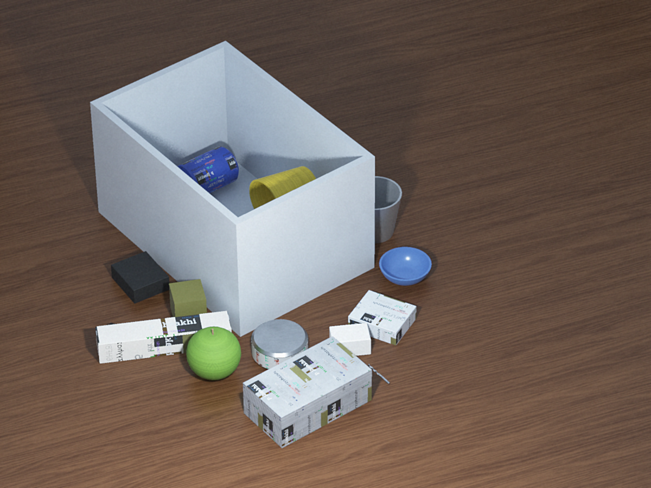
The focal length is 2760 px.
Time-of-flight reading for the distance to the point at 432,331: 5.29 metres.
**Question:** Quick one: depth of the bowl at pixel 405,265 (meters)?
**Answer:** 5.43 metres

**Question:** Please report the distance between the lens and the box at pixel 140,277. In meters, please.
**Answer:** 5.36 metres

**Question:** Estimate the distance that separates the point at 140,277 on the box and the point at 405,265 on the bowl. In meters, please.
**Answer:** 0.52 metres

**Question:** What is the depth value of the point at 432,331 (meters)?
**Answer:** 5.29 metres

